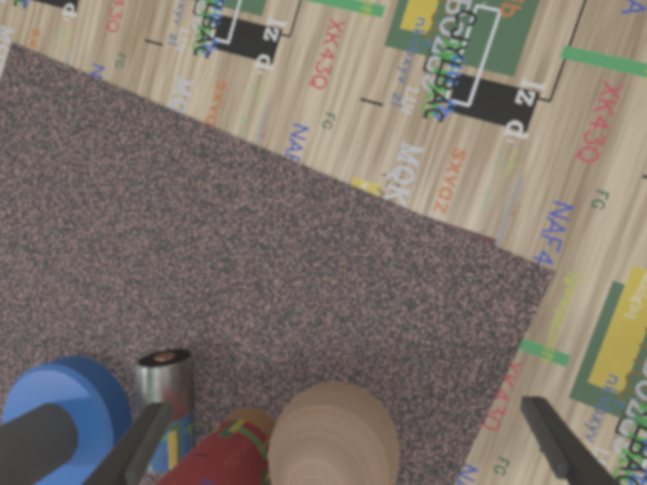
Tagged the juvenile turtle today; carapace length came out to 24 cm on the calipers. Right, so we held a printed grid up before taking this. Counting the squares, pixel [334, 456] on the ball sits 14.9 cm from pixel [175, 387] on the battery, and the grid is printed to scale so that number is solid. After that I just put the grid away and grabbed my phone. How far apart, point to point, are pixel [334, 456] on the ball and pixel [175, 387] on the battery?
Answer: It comes to 14.9 cm.
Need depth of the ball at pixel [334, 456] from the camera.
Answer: That's 25.5 cm.
